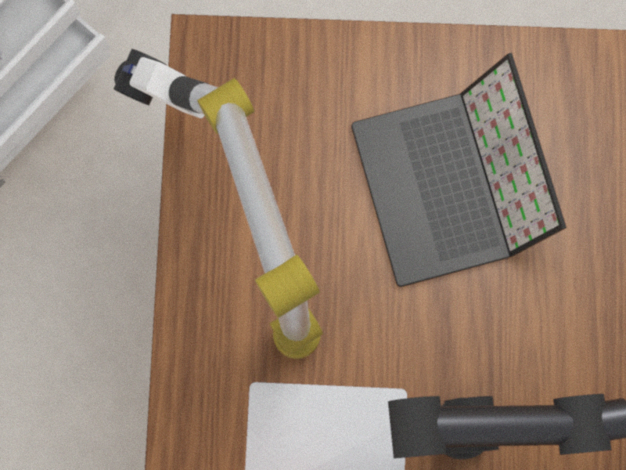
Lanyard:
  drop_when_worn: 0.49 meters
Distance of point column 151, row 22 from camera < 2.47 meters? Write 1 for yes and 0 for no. 0
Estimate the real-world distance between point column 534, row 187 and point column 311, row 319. Looks like 0.44 meters.
